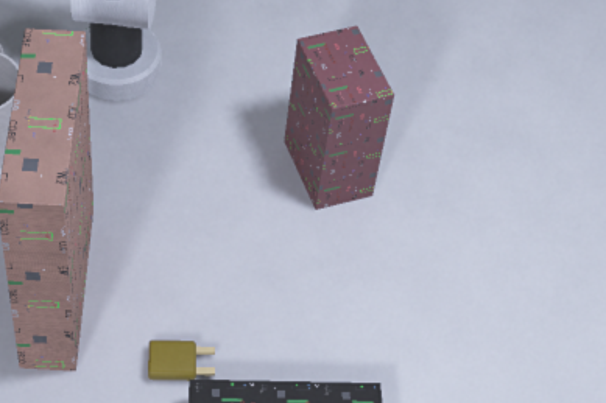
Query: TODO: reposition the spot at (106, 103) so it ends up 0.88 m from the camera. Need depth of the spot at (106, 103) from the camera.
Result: 1.5 m
